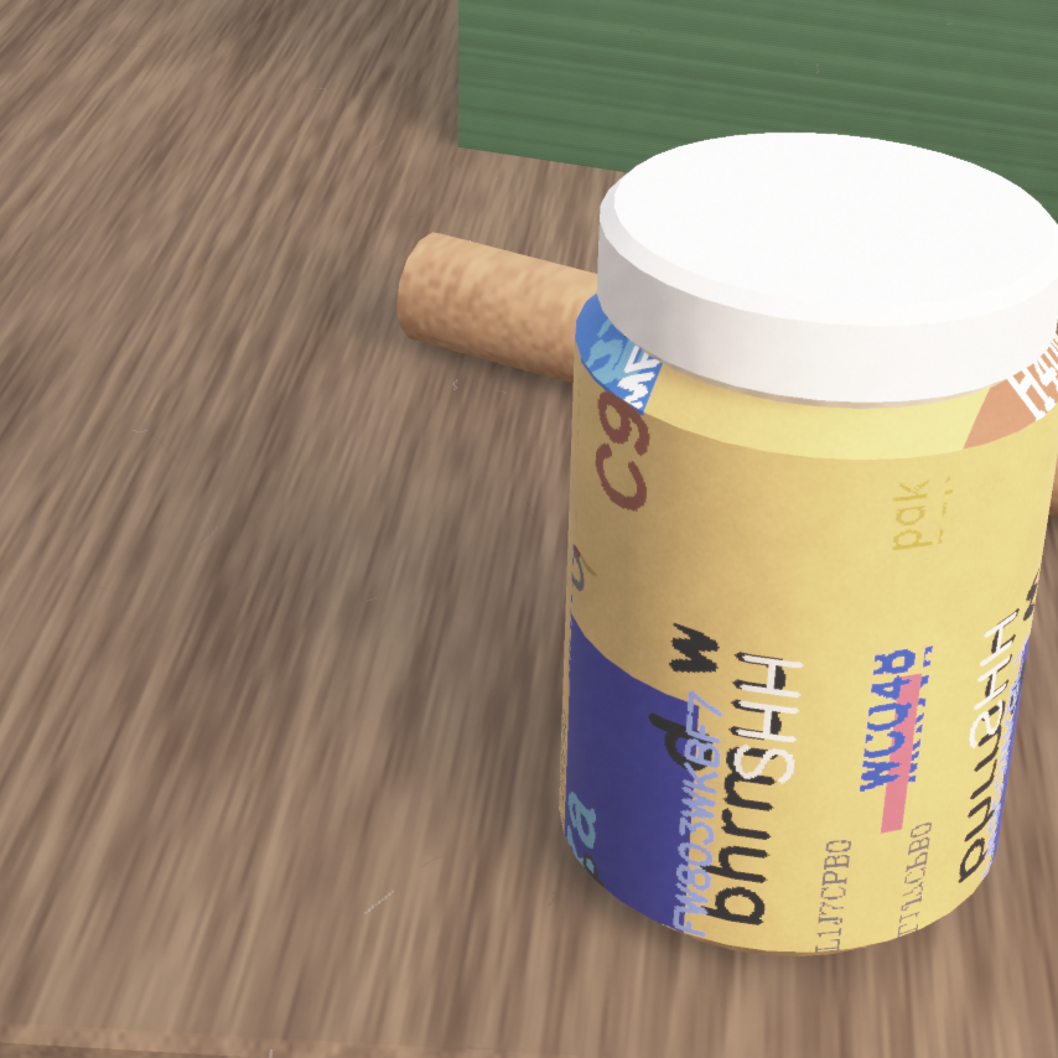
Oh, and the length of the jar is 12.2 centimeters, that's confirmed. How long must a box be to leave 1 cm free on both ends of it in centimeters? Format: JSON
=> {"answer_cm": 14.2}
